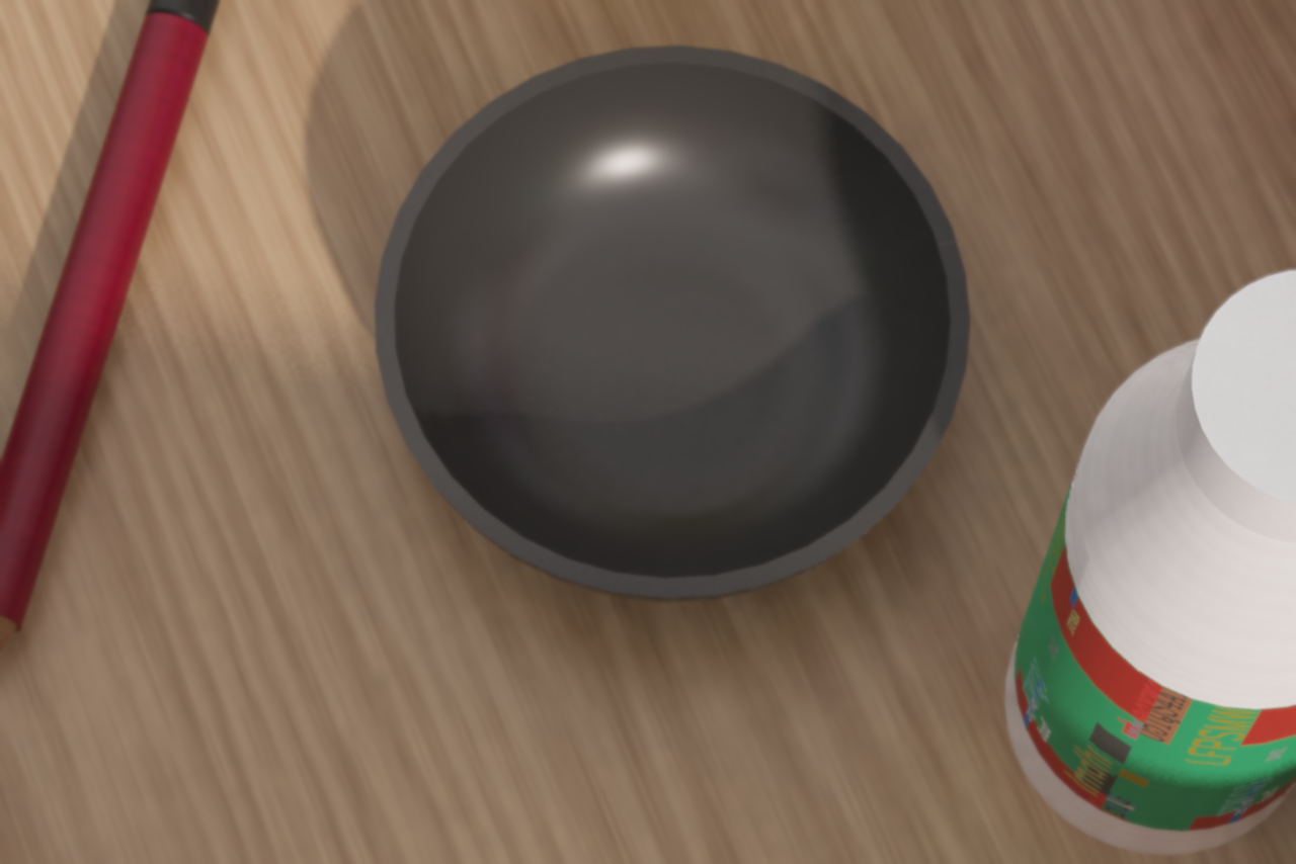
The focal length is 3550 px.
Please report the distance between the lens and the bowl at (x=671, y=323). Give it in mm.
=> 559 mm
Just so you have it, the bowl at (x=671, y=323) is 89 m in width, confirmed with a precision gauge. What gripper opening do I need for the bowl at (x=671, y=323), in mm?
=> I think there's been a mix-up: it looks like 89 mm, not 89 m.
